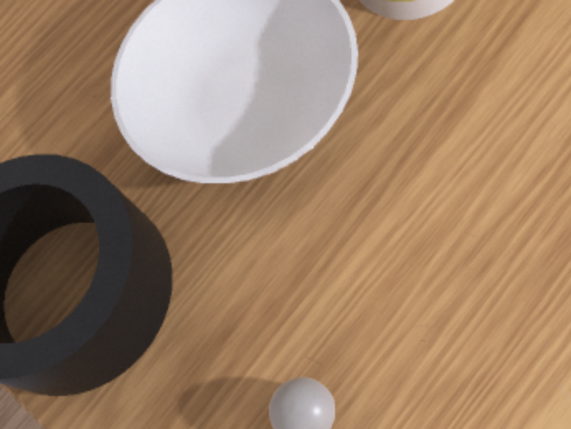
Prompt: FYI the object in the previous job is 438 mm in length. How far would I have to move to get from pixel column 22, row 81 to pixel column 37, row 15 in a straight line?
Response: 46 mm

